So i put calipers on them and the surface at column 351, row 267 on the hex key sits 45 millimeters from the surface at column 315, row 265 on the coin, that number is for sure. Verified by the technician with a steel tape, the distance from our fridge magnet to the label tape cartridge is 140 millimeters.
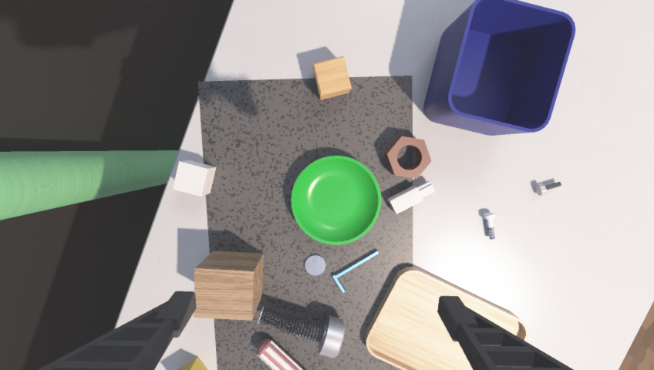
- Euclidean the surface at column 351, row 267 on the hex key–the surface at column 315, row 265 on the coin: 45 millimeters
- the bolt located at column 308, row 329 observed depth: 408 millimeters
